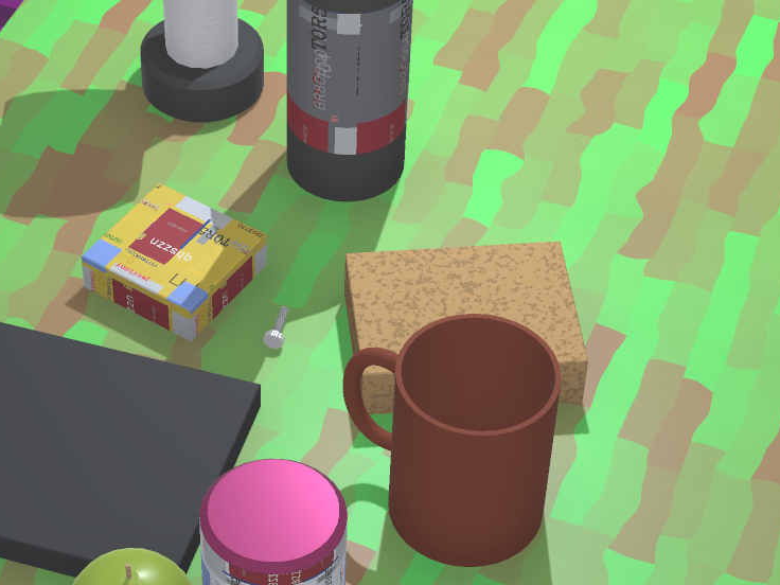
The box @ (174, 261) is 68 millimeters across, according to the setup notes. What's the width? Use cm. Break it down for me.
Real size = 6.8 cm (given)
So the width is 6.8 cm.
